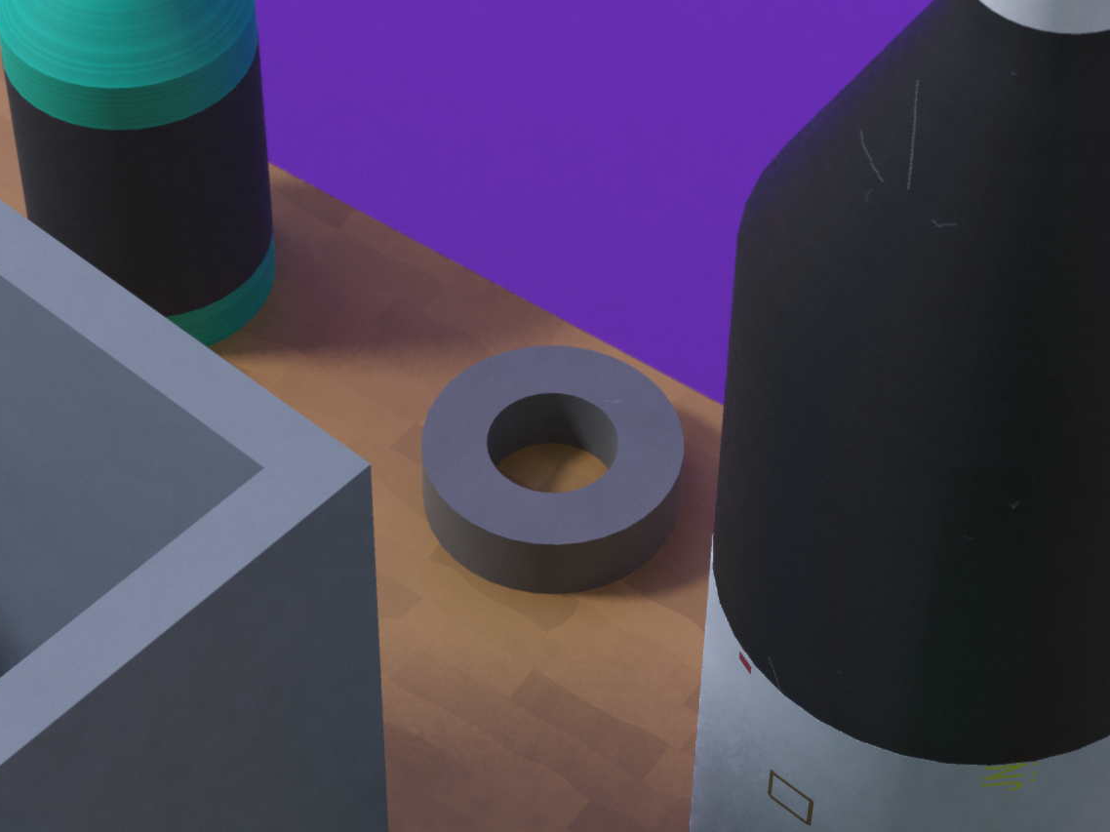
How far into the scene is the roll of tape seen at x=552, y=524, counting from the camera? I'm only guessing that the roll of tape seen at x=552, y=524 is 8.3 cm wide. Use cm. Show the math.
Real size ≈ 6.3 cm
Endpoints: (421, 469), (682, 469)
Size in pixels = 682 - 421 = 261 px
Focal length ≈ 3150 px
Depth = focal length * real size / size in pixels = 3150 * 6.3 / 261 = 76.0 cm
